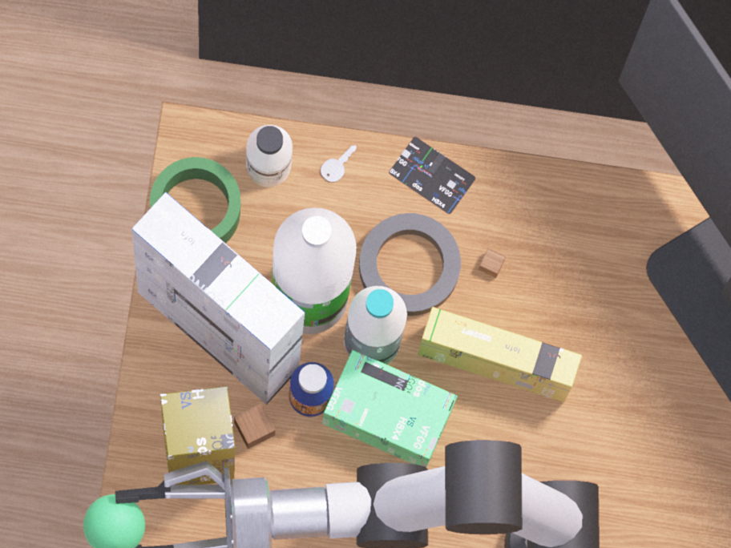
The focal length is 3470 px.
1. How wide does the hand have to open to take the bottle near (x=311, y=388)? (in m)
0.05
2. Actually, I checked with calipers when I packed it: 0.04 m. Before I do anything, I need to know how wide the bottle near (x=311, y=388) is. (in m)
0.04
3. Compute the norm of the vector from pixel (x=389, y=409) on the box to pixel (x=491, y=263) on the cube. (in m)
0.18
